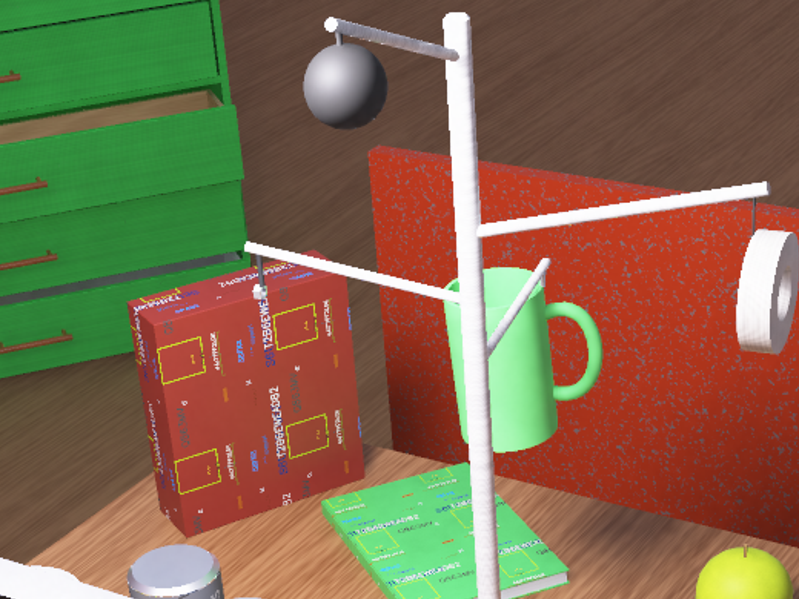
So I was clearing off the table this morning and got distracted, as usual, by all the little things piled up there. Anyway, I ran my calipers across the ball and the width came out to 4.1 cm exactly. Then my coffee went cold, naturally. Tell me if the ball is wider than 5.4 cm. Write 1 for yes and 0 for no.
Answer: 0
